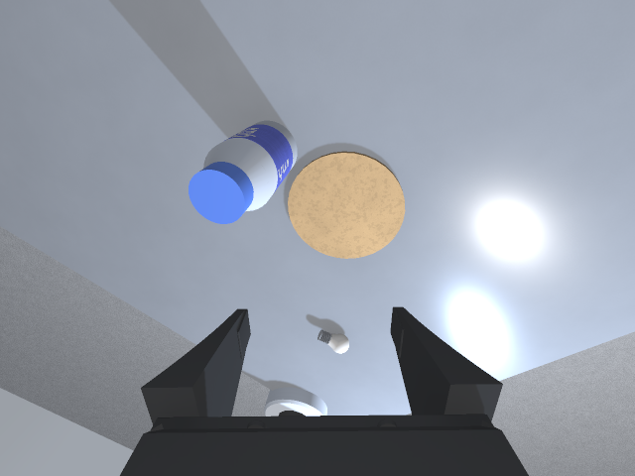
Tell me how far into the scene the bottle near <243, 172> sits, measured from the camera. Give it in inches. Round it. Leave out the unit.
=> 6
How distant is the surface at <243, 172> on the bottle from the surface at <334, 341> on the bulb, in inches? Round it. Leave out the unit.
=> 9
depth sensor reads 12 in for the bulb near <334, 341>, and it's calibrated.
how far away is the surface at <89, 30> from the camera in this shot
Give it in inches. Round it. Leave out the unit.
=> 8
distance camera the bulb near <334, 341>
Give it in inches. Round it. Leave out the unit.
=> 12
